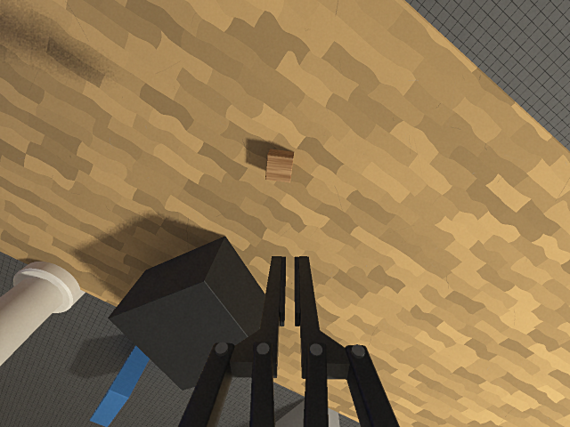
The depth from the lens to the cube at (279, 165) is 12.4 in.
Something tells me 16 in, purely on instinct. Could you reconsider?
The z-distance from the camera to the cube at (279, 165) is 12.4 in.
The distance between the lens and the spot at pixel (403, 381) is 20.1 in.
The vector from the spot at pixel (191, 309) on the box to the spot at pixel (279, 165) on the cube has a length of 7.6 in.
